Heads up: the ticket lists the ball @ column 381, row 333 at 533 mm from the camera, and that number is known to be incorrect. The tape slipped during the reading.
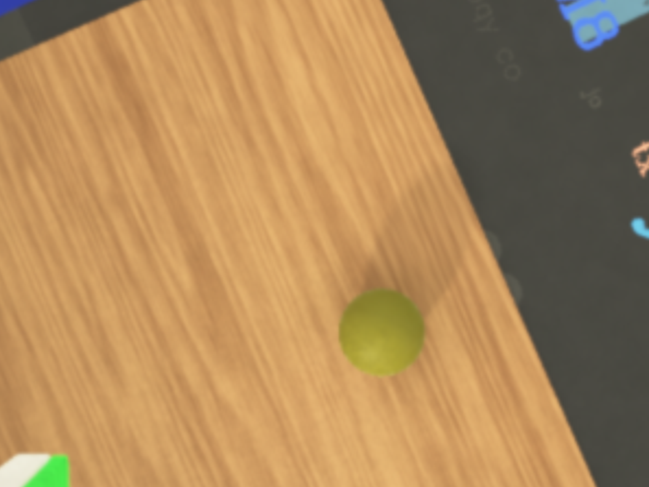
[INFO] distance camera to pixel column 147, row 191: 462 mm
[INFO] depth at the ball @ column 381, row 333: 415 mm
